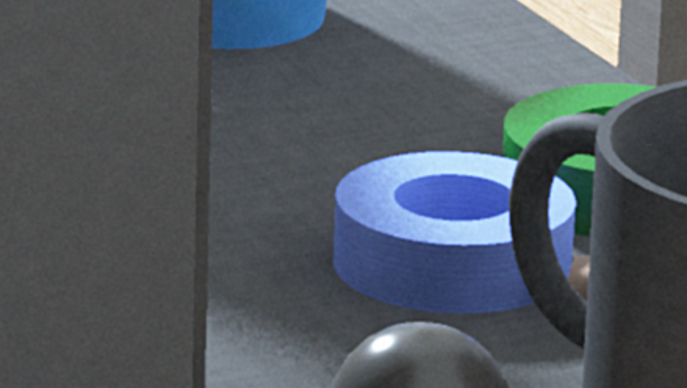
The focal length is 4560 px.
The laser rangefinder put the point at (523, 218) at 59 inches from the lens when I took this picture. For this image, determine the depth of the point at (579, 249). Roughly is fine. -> 64 inches
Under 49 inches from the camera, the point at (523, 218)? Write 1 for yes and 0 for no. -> 0
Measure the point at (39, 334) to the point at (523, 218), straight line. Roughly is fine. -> 13 inches
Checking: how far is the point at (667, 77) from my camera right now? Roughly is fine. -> 169 inches
